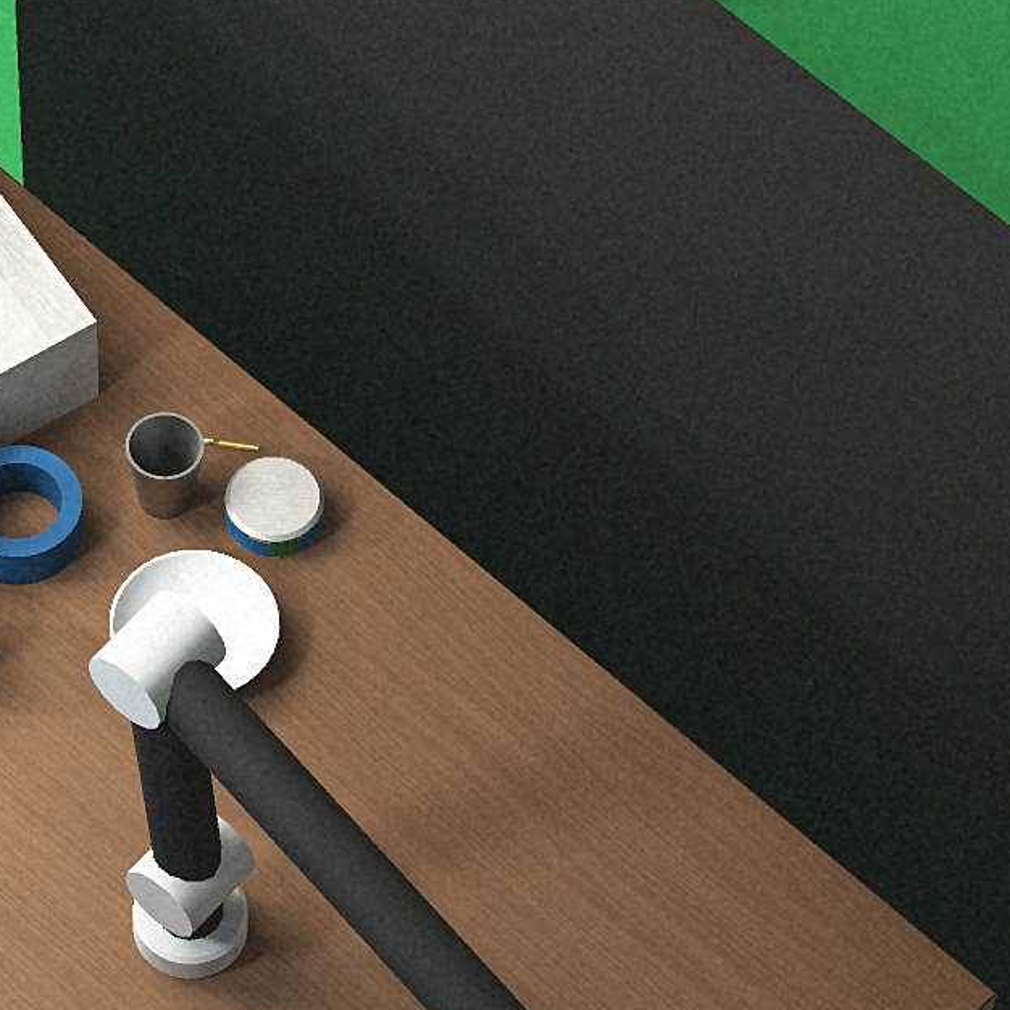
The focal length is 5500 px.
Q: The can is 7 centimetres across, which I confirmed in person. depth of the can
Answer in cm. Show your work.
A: Actual size ≈ 7.0 cm (given)
Edge pixels: (225, 506), (323, 506)
Size in pixels = 323 - 225 = 98 px
Depth = focal length * actual size / size in pixels = 5500 * 7.0 / 98 = 392.9 cm
